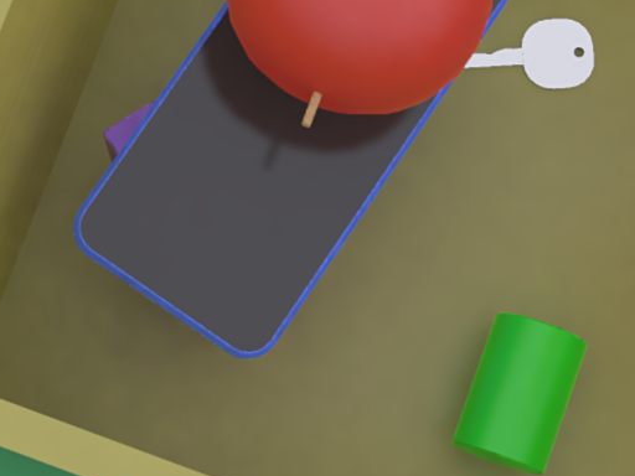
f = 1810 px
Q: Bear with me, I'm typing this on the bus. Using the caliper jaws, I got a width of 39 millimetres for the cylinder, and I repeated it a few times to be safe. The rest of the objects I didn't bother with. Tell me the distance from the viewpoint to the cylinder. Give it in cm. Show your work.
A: Real size = 3.9 cm, as given
Endpoints: (473, 377), (564, 407)
Size in the image = √((564 - 473)² + (407 - 377)²) = 96 px
Depth = focal length · real size / size in the image = 1810 · 3.9 / 96 = 73.5 cm
